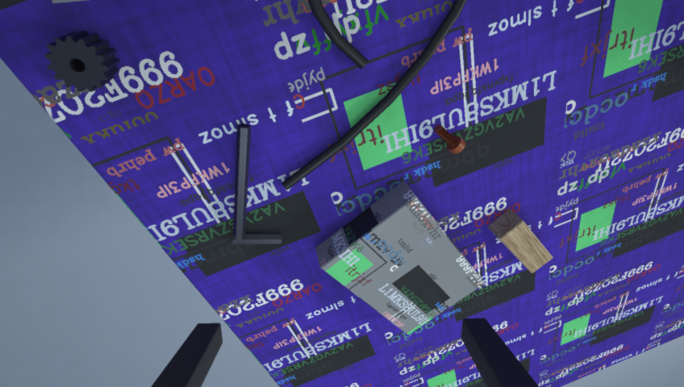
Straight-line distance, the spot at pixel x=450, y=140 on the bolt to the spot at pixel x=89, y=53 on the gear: 8 in.
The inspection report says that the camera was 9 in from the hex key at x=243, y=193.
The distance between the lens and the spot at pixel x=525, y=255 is 12.5 in.
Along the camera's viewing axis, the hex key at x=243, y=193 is 9 in out.
